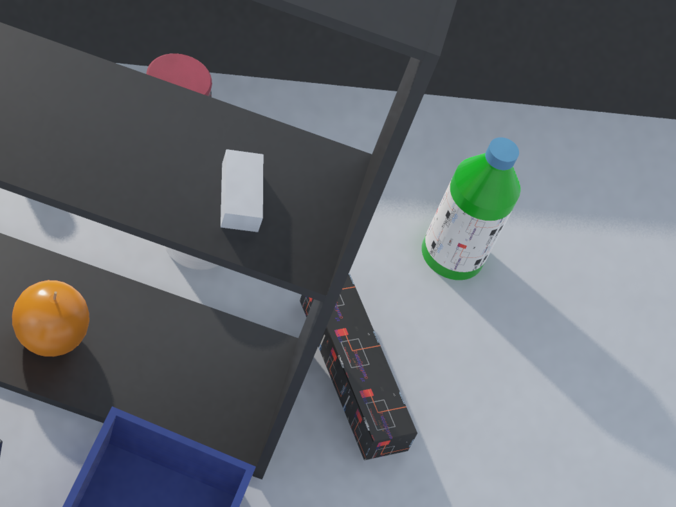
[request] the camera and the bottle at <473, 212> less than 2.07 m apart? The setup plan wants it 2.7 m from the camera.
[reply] Yes
